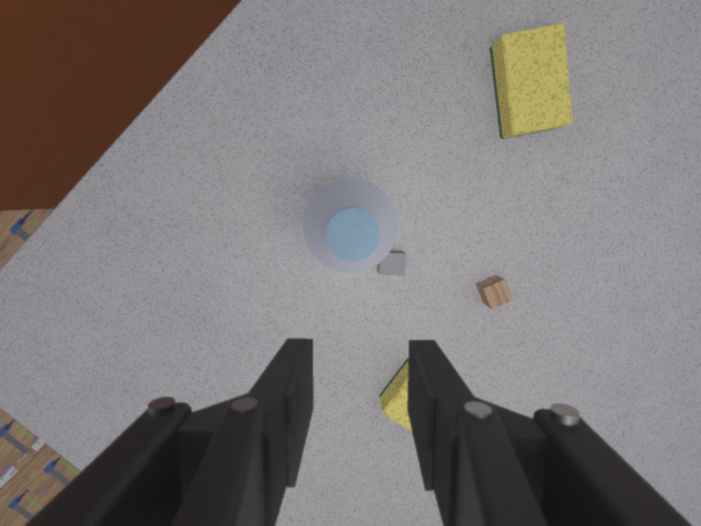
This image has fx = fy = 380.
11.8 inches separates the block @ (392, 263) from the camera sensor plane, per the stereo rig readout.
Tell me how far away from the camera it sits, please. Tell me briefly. Relative to the camera, the block @ (392, 263) sits at a depth of 11.8 inches.
